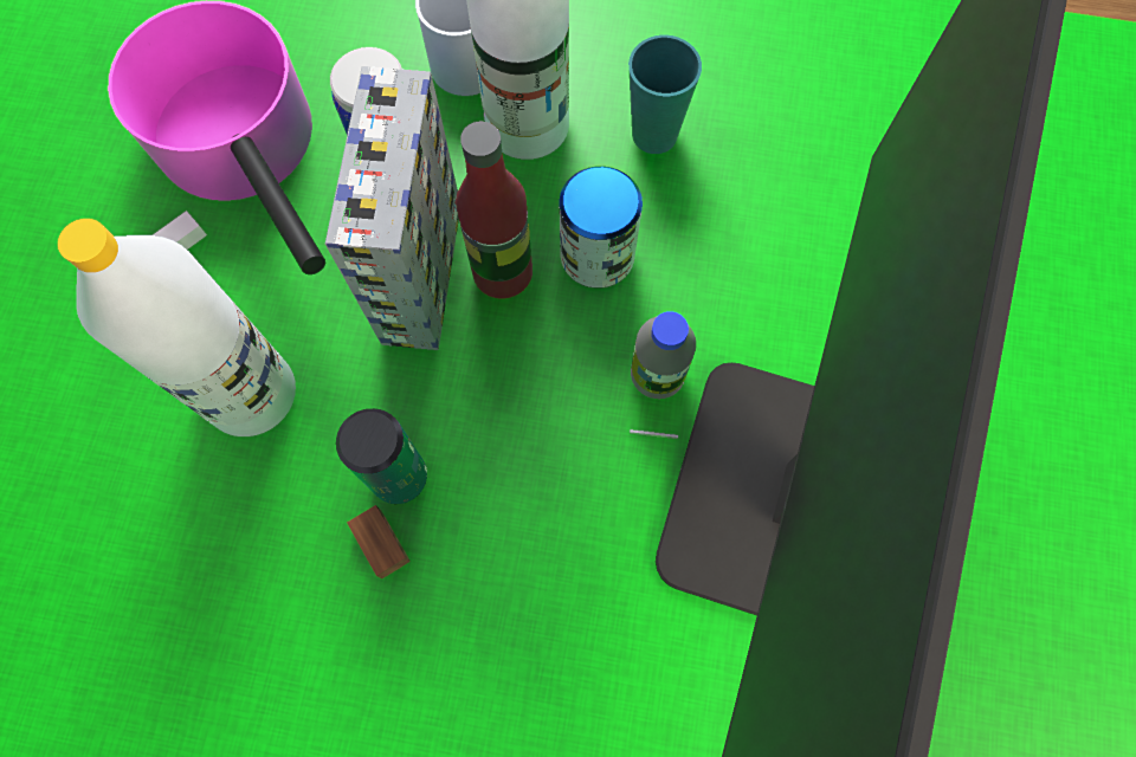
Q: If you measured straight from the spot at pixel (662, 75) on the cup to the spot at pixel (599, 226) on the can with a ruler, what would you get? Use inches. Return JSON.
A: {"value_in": 8.2}
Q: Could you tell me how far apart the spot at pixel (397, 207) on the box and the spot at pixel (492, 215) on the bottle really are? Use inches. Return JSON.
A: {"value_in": 3.6}
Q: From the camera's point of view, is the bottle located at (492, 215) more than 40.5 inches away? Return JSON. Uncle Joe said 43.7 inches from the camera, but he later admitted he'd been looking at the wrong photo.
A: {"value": false}
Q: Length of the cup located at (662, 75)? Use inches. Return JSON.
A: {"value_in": 4.4}
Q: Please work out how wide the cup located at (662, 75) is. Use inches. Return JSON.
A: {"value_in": 2.3}
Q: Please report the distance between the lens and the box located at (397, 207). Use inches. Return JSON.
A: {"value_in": 27}
